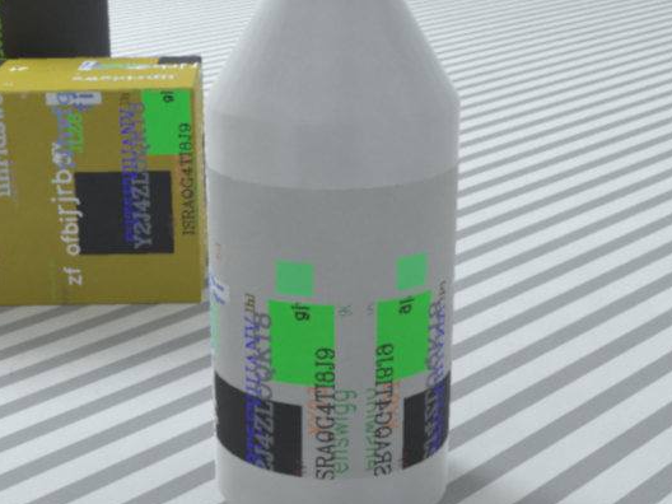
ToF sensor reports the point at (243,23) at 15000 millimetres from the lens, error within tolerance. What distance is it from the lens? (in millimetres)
About 1108 millimetres, going by the photo. Is 15000 millimetres a typo?
